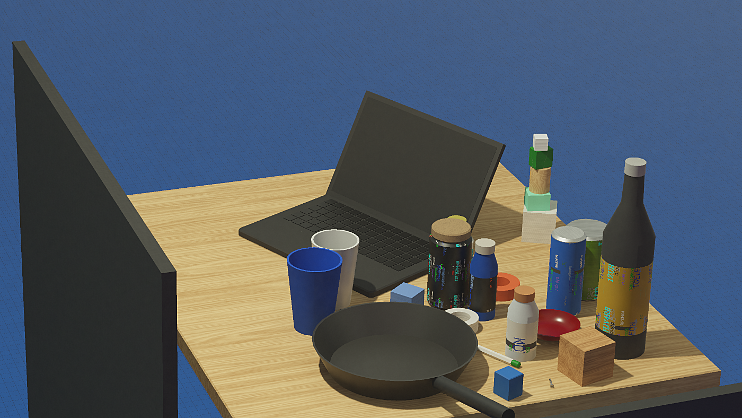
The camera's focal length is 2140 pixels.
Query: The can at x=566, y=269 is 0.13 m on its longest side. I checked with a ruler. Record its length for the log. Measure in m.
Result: 0.13 m.
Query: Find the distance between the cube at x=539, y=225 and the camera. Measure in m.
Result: Roughly 3.49 m.
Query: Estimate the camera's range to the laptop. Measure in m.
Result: Roughly 3.54 m.
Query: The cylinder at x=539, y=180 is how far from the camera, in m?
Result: Roughly 3.47 m.
